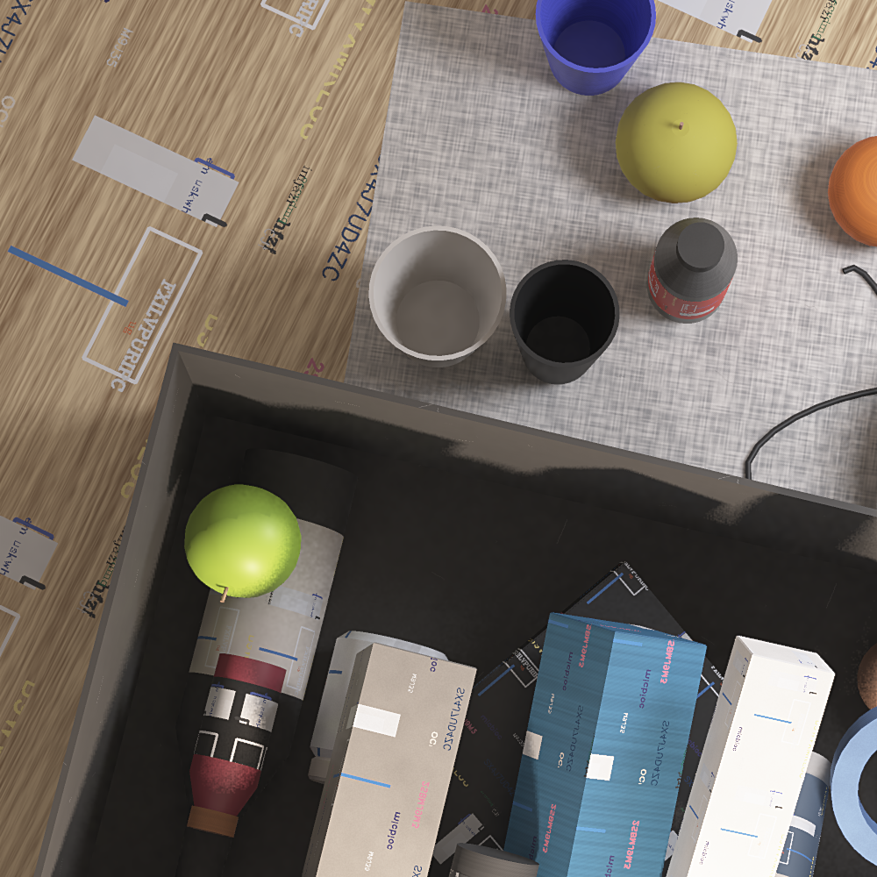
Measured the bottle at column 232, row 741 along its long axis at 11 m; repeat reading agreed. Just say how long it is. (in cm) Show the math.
11 m can't be right, so I'll go by the picture.
Distance ≈ 185.7 cm
Endpoints: (210, 831), (253, 659)
Size in the image = √((253 − 210)² + (831 − 659)²) = 177 px
Focal length ≈ 2990 px
True size = distance × size in the image ÷ focal length = 185.7 × 177 ÷ 2990 = 11.0 cm
